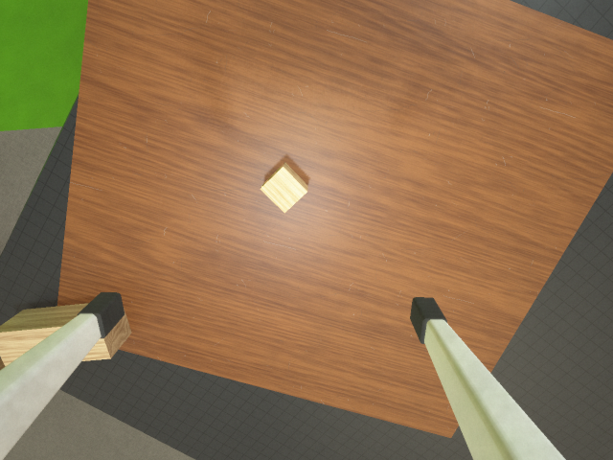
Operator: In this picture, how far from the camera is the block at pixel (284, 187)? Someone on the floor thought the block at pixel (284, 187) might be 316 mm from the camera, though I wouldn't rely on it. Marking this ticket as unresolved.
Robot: 292 mm
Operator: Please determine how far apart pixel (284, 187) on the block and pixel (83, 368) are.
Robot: 306 mm
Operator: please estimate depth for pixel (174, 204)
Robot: 323 mm
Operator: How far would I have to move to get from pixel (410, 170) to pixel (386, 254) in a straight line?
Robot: 81 mm
